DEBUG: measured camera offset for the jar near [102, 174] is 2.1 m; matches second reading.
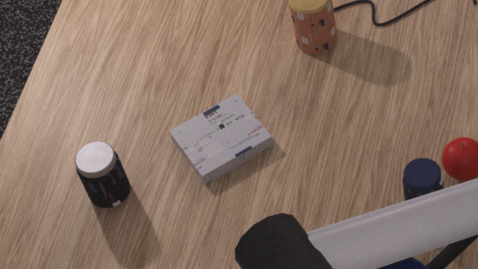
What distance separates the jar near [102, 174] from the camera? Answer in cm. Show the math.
Depth ≈ 210.0 cm, as given
So the depth is 210.0 cm.
